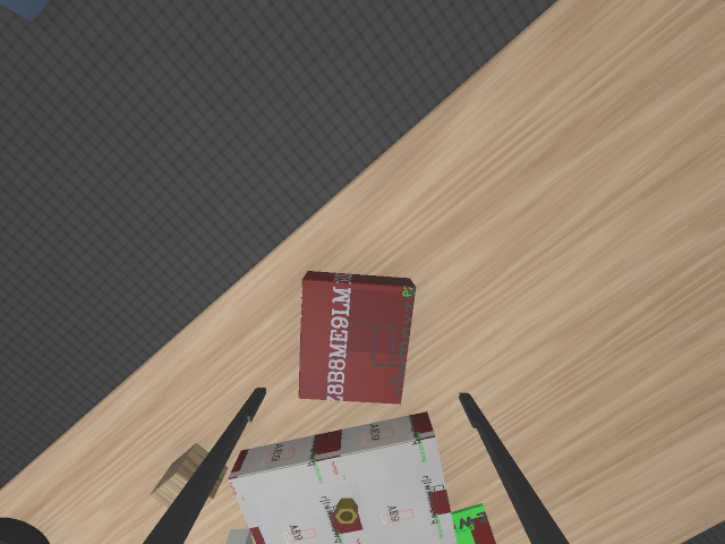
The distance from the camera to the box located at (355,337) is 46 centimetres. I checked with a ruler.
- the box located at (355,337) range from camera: 46 centimetres
